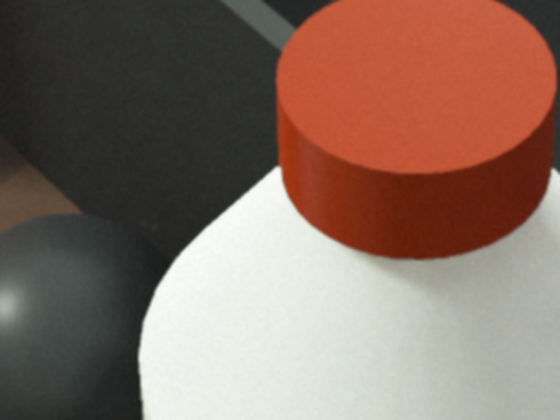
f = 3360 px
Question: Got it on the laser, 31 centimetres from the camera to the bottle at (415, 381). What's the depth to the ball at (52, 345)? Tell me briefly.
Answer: The depth is 40.9 centimetres.

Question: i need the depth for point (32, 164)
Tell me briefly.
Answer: The depth is 47.3 centimetres.

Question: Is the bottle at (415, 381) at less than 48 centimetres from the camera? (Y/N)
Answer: Y

